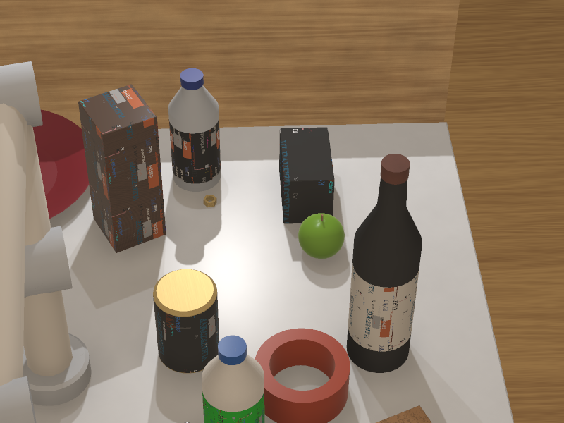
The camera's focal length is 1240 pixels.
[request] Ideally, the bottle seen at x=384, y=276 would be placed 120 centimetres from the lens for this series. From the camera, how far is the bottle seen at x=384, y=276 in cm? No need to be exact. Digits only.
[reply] 137
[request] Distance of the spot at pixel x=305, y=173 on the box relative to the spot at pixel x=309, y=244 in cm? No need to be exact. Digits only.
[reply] 10
